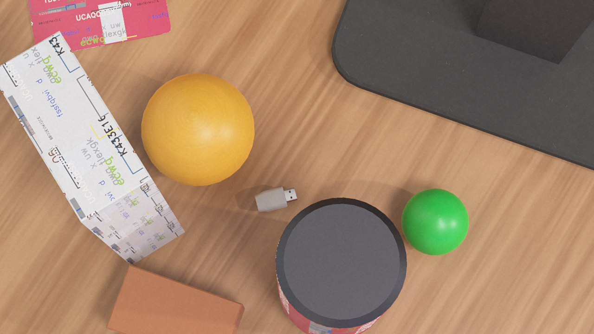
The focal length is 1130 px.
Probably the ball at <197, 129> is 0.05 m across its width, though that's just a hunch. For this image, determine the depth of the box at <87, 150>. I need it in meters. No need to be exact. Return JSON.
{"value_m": 0.53}
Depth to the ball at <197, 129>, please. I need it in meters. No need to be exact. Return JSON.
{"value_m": 0.64}
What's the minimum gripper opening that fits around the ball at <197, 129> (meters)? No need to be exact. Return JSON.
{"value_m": 0.06}
